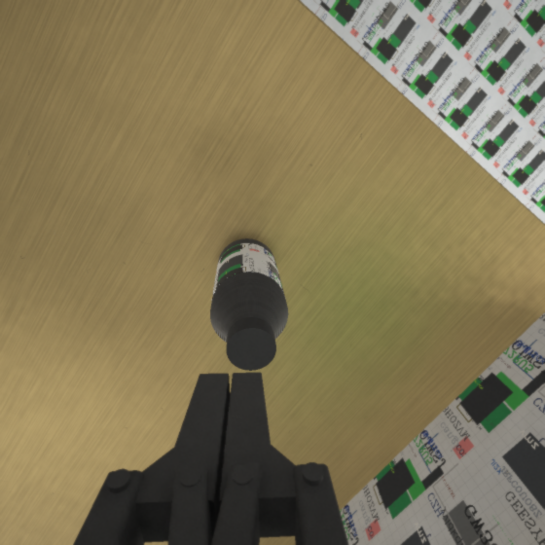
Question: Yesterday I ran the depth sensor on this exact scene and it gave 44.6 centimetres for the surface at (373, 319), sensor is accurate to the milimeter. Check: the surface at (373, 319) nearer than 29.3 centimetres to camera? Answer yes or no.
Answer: no

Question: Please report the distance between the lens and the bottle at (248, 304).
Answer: Depth: 27 centimetres.

